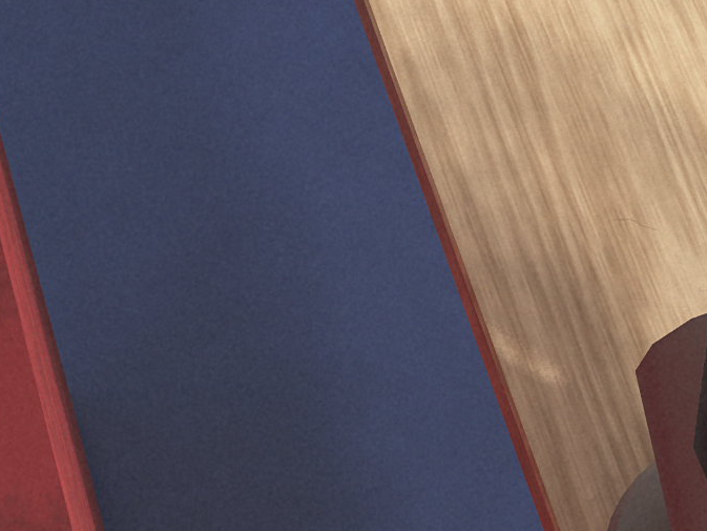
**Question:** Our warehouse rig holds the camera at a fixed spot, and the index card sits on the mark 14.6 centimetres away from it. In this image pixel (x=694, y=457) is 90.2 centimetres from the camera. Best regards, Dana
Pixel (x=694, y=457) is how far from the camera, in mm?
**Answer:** 902mm

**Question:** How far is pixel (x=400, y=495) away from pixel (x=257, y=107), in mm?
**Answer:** 396mm

